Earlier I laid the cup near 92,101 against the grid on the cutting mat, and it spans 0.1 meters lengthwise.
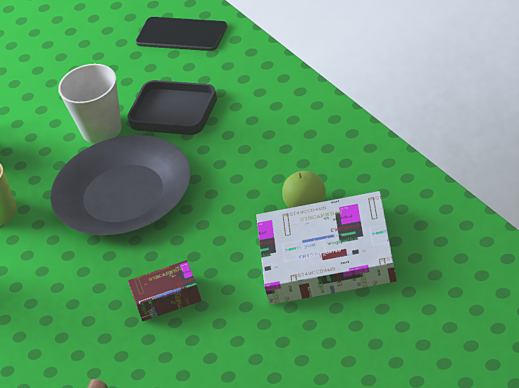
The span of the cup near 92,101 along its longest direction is 0.1 meters.
